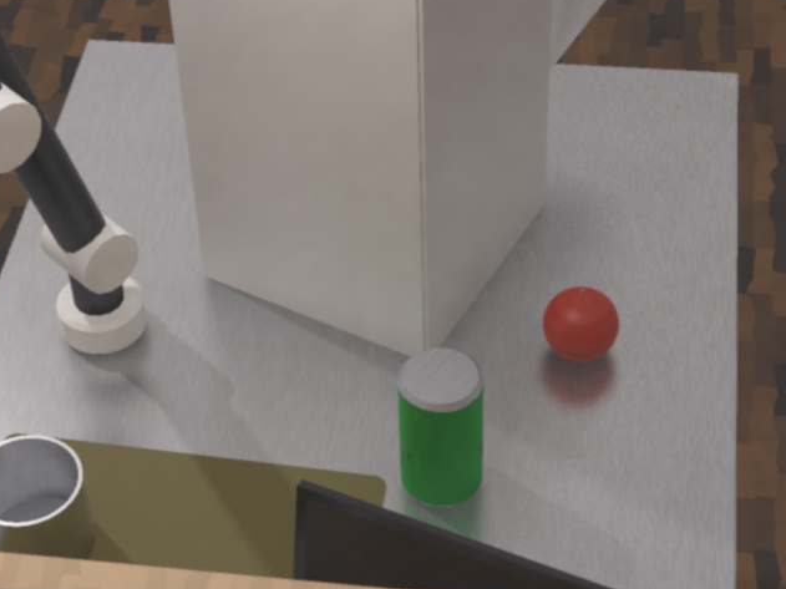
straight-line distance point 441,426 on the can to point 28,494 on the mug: 0.35 m
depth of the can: 1.51 m
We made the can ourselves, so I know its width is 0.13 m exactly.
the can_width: 0.13 m
